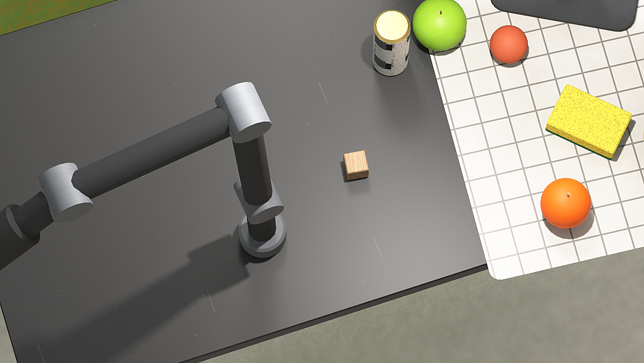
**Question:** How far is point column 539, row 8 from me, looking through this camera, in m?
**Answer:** 3.31 m

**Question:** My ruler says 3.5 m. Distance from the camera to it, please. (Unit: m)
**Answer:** 3.5 m

